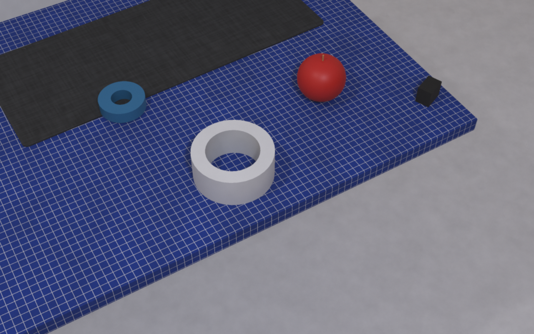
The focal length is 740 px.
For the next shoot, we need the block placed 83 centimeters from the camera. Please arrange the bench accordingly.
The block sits 111.7 centimeters from the camera.
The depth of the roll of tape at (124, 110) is 110 centimeters.
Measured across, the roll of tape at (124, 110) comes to 6.9 centimeters.
